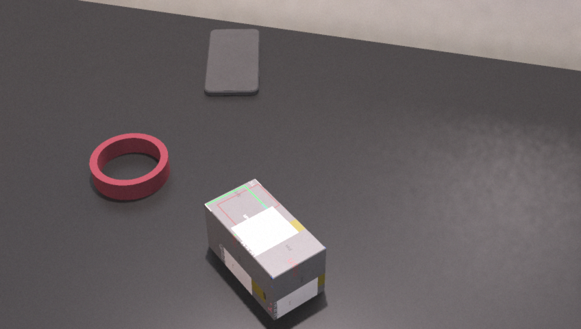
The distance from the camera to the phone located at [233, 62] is 111.3 centimetres.
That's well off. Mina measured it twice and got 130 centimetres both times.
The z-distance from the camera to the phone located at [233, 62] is 130 centimetres.
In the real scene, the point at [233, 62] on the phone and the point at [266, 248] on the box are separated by 48.1 centimetres, point to point.
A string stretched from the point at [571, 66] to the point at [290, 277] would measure 77.5 centimetres.
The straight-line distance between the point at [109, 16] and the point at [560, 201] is 85.1 centimetres.
